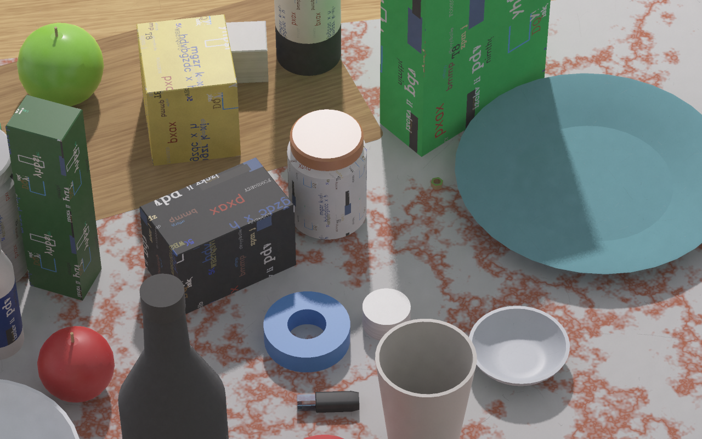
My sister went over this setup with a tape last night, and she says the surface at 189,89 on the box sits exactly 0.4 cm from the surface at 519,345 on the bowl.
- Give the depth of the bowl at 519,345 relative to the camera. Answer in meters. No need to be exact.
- 1.9 meters
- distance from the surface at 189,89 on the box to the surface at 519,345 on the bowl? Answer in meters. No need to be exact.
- It looks closer to 0.4 meters, so I'd double-check that 0.4 cm.
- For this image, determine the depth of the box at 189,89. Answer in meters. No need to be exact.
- 2 meters
